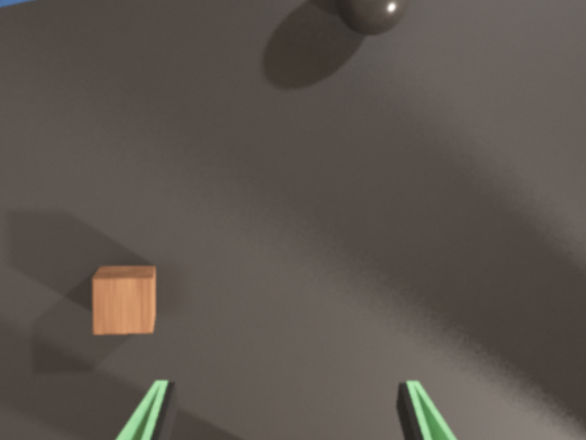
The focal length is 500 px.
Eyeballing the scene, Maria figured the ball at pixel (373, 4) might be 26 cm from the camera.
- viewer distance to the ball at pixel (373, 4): 19.1 cm
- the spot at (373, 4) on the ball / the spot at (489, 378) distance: 18.8 cm
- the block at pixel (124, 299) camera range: 19 cm
